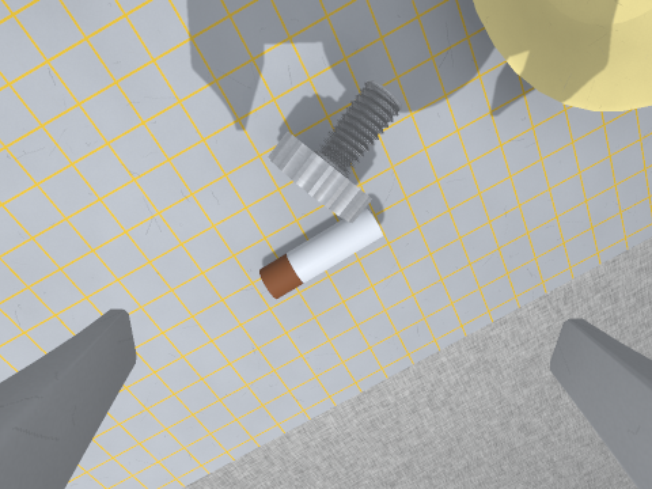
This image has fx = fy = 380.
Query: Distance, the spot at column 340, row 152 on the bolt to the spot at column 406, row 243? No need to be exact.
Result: about 3 in
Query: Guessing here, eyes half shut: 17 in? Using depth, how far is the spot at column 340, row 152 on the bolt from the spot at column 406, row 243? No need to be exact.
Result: about 3 in
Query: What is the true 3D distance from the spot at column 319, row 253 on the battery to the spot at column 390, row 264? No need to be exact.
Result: about 2 in
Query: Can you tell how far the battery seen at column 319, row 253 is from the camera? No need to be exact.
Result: about 8 in
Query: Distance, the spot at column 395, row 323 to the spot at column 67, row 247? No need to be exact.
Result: about 7 in
